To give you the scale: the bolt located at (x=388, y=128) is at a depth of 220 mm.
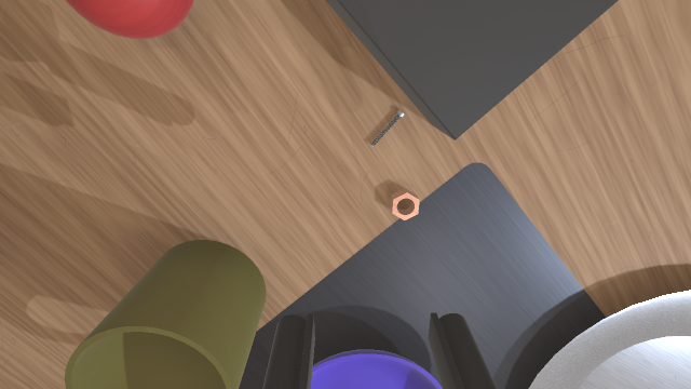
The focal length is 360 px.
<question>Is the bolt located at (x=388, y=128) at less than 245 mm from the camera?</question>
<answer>yes</answer>
